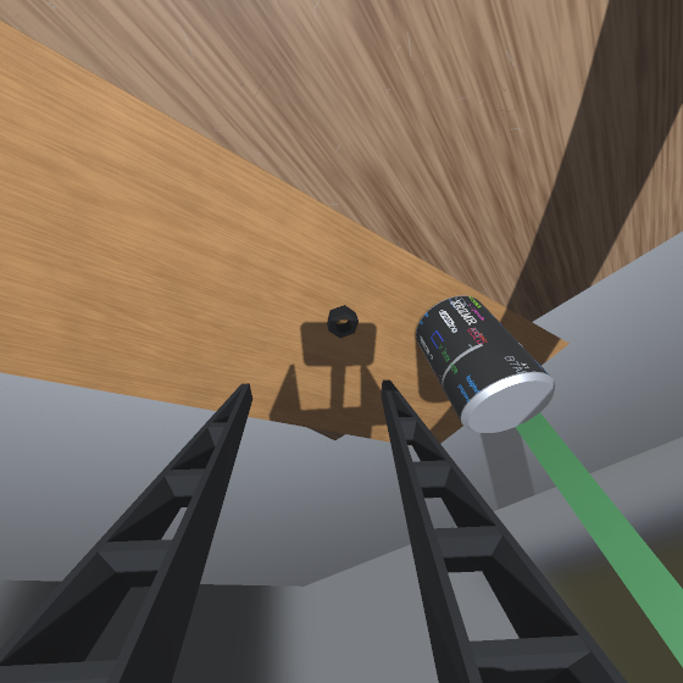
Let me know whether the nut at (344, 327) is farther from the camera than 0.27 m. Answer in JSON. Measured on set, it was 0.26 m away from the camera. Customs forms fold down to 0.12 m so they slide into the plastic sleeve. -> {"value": false}
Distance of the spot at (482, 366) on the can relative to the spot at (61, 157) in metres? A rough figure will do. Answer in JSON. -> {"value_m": 0.28}
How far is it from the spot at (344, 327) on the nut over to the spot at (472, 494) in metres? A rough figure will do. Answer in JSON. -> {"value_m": 0.19}
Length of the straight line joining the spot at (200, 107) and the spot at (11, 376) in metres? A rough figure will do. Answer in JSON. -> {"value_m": 1.65}
